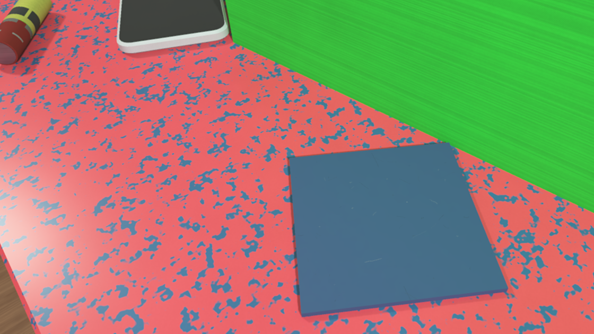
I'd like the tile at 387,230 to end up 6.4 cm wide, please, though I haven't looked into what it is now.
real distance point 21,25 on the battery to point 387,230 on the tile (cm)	27.1
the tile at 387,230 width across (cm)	8.2
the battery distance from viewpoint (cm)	31.4
